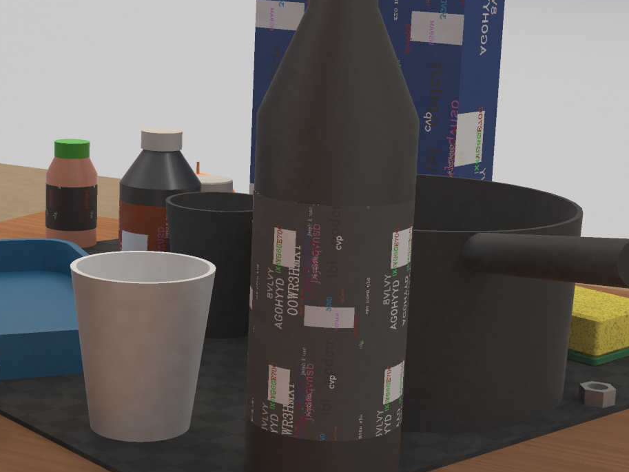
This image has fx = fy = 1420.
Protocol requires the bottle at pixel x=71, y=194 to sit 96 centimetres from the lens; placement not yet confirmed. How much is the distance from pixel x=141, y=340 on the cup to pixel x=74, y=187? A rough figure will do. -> 49 centimetres
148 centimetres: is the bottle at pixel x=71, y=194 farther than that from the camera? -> no
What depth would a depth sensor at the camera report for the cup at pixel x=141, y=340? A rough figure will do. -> 74 centimetres
